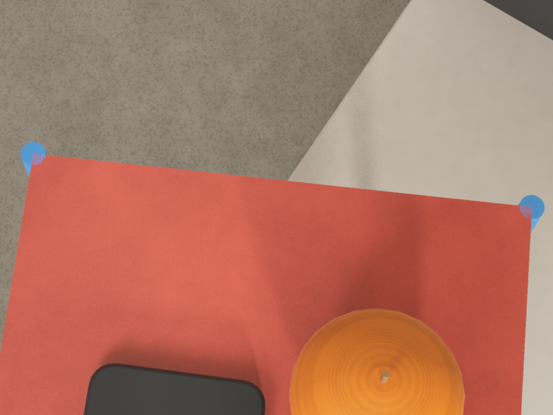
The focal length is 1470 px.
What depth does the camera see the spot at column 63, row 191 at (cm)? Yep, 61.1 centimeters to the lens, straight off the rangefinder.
61.1 centimeters
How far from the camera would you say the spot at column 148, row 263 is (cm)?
60.2 centimeters
